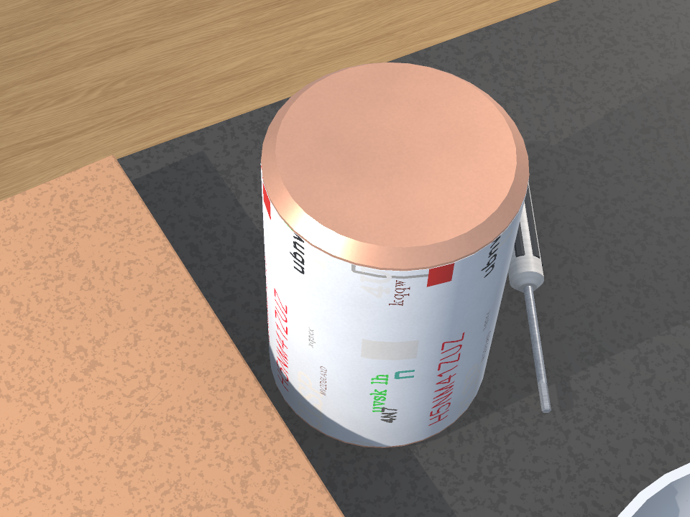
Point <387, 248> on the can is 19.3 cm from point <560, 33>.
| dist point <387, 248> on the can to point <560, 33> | 19.3 cm |
